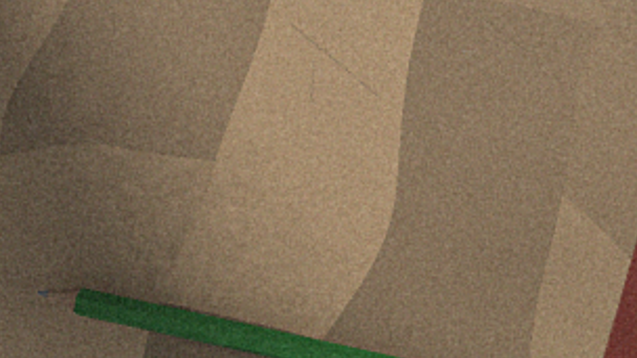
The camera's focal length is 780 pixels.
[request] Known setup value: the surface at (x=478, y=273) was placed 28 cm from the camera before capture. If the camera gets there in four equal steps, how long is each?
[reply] 7 cm
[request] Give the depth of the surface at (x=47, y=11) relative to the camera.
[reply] 27.5 cm
